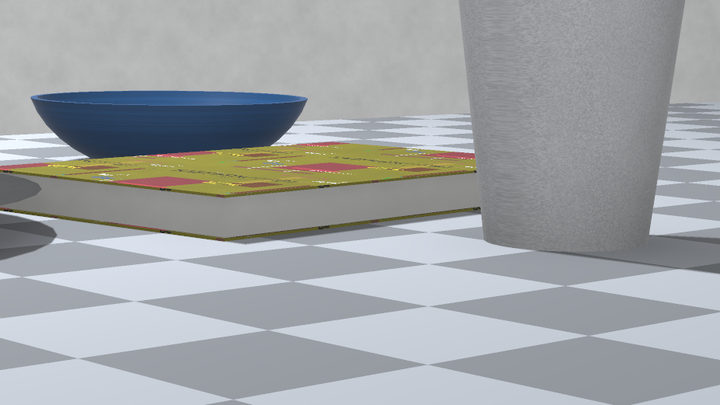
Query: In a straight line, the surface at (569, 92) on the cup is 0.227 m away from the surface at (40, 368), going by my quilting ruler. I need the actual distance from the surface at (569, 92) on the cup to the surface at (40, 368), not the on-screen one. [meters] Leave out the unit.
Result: 0.227
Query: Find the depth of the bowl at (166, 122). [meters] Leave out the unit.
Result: 0.781
